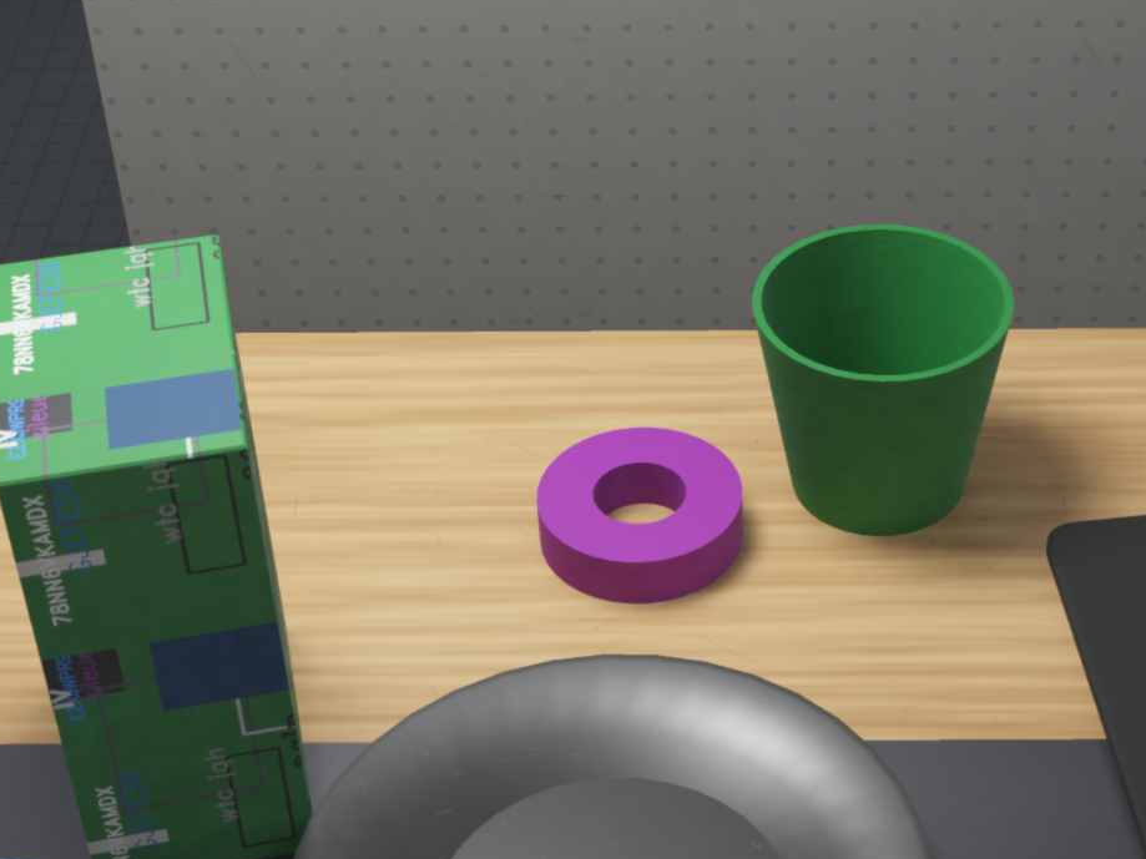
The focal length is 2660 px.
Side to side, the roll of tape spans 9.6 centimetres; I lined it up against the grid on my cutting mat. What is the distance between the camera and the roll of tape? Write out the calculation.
True size = 9.6 cm (given)
Edge pixels: (538, 515), (742, 515)
Size in pixels = 742 - 538 = 204 px
Depth = focal length * true size / size in pixels = 2660 * 9.6 / 204 = 125.2 cm
